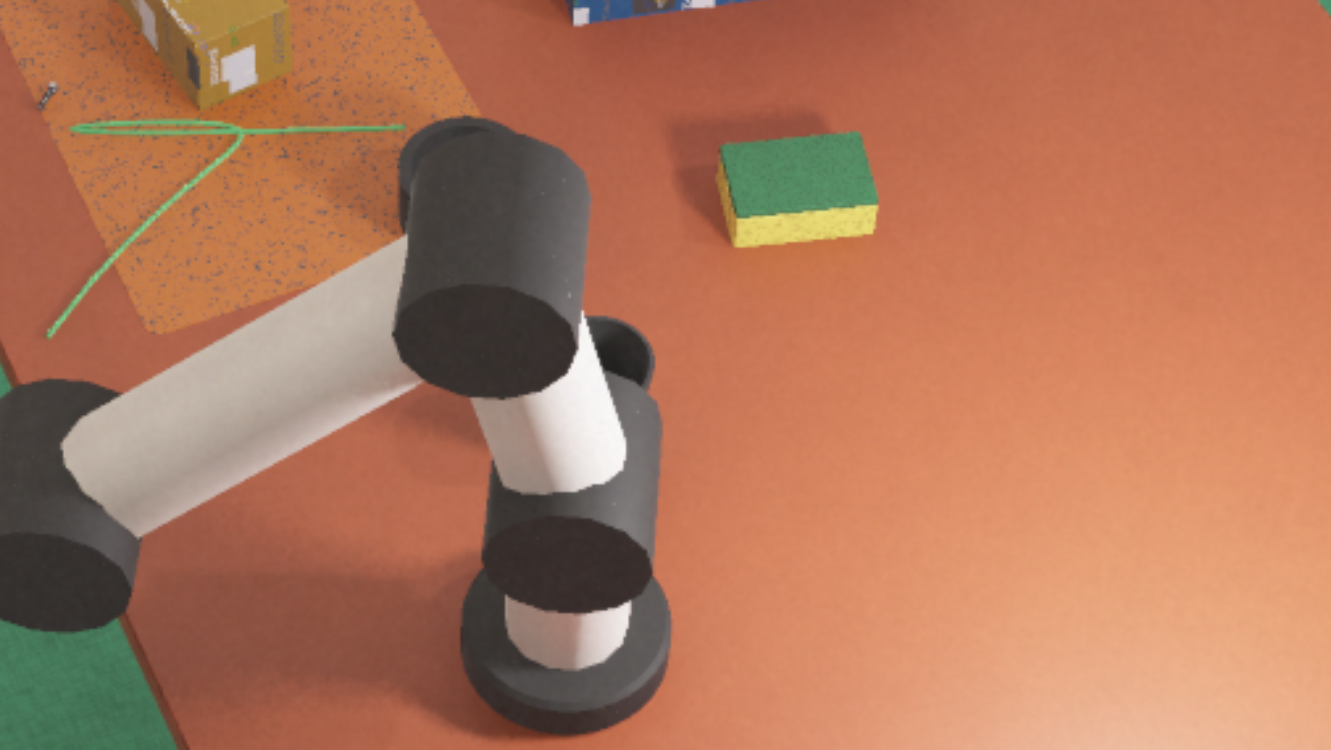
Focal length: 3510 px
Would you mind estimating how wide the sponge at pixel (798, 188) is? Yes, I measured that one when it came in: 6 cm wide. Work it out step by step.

Actual size ≈ 6.0 cm (your figure)
Answer: 6.0 cm
